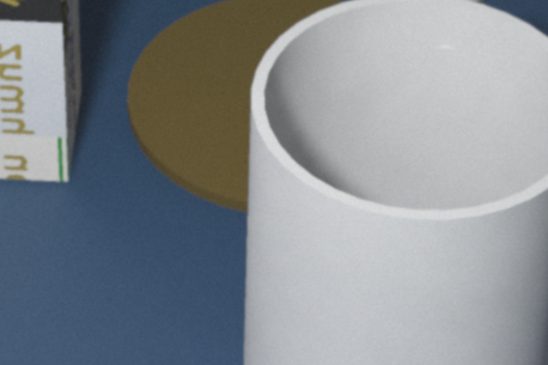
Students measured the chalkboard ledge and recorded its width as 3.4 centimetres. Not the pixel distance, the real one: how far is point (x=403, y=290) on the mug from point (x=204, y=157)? about 13.9 centimetres
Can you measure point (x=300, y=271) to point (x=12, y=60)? about 12.4 centimetres
